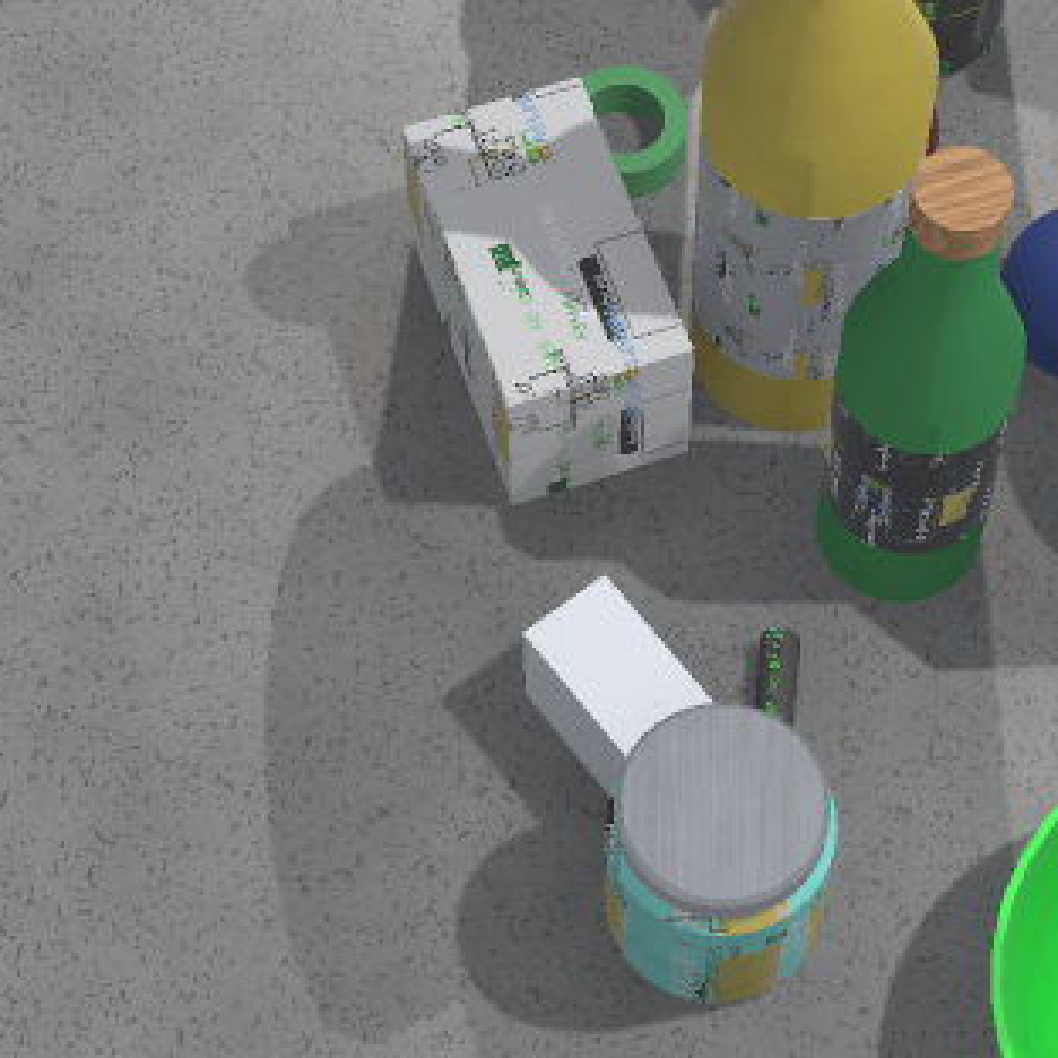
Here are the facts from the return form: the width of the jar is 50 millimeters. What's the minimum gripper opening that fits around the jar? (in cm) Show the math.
True span = 5.0 cm, as given
So the width is 5.0 cm.
